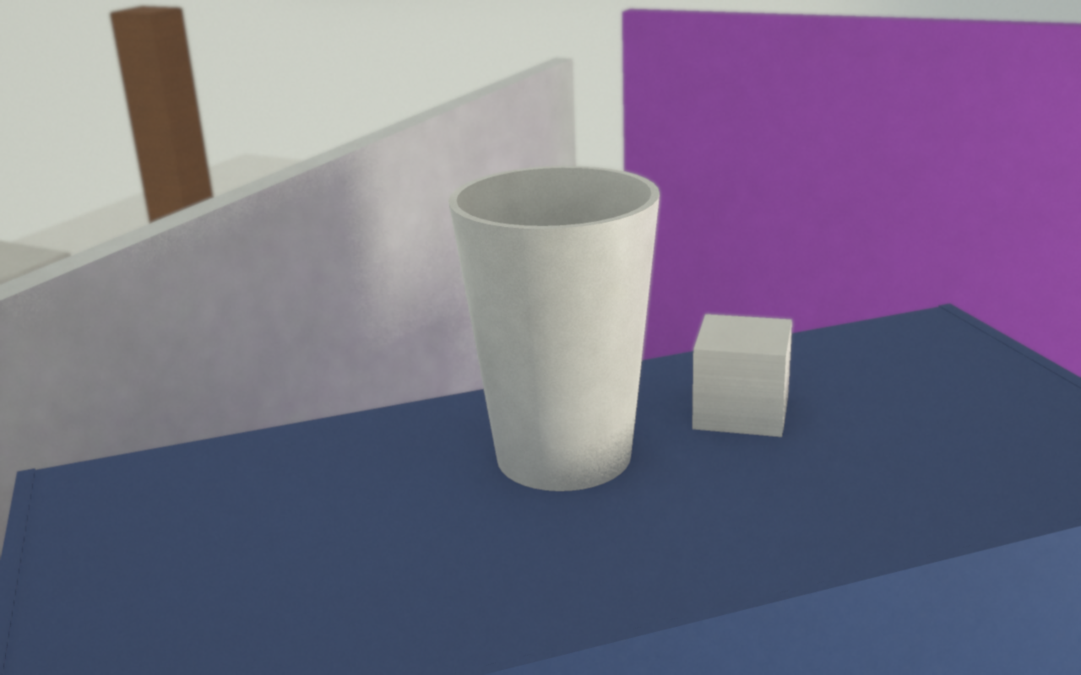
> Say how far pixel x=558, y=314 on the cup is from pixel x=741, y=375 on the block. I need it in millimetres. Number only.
103
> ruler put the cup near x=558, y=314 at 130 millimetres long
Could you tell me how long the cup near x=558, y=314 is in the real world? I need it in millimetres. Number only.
130
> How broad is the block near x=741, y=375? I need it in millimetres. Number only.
39
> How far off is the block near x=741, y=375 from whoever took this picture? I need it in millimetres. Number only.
483
